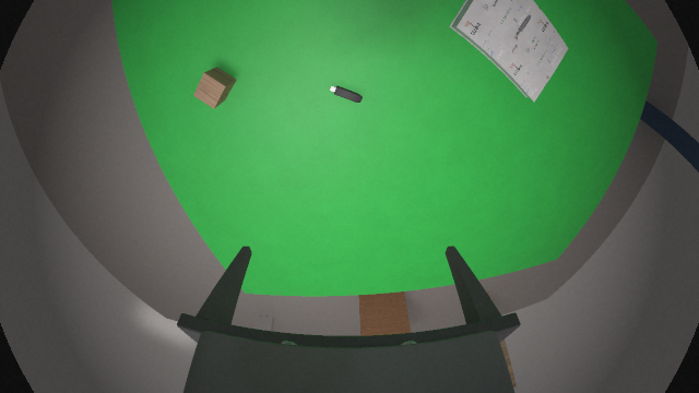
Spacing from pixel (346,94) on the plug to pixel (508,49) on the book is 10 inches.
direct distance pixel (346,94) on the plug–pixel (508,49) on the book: 10 inches.
